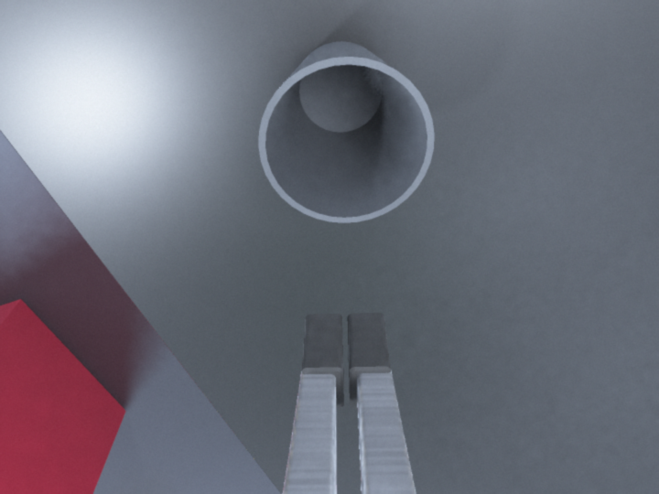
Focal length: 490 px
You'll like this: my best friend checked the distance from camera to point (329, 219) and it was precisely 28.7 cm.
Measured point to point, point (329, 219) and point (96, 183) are 21.3 cm apart.
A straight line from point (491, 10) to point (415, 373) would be 35 cm long.
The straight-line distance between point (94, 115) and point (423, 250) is 28.1 cm.
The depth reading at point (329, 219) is 28.7 cm.
